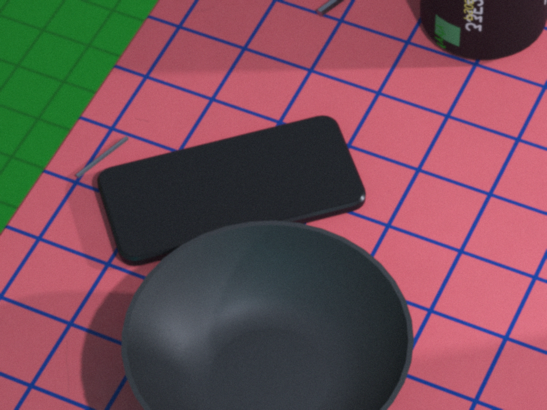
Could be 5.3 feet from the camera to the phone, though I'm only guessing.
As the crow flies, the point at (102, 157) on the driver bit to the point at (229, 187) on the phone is 0.3 feet.
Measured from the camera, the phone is 4.1 feet away.
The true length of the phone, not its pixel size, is 0.5 feet.
